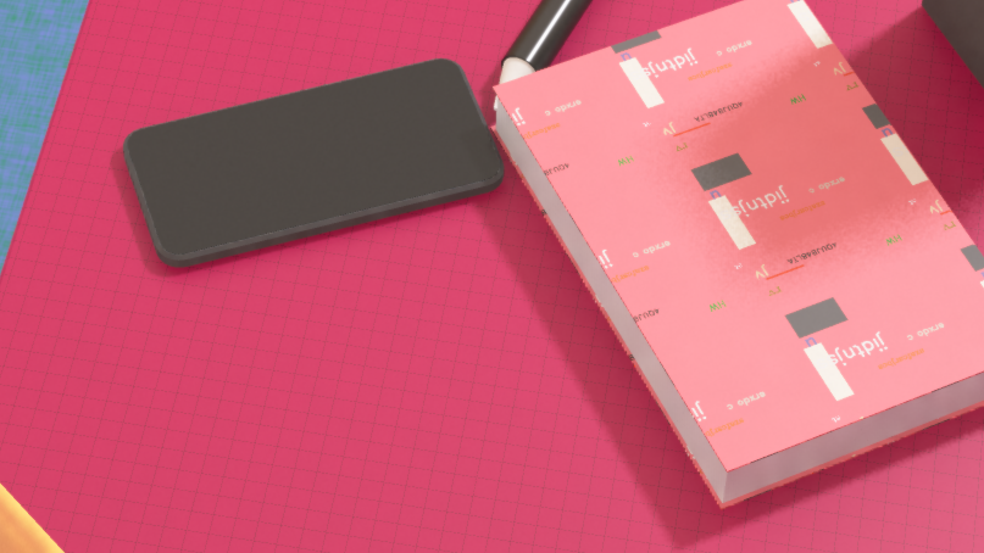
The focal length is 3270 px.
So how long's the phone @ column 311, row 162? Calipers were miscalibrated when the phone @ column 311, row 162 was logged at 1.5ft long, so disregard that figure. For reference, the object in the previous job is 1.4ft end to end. 0.5ft
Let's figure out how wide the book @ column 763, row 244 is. 0.5ft
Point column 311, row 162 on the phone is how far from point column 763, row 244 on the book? 0.6ft
